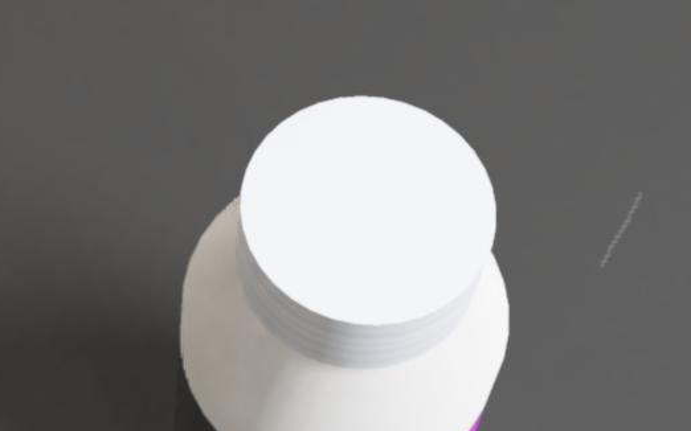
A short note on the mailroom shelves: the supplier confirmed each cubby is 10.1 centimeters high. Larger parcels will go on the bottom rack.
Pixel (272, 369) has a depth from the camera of 26.3 centimeters.
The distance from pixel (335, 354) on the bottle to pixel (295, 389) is 1 centimeter.
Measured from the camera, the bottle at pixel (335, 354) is 25.6 centimeters away.
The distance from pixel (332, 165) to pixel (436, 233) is 1.5 centimeters.
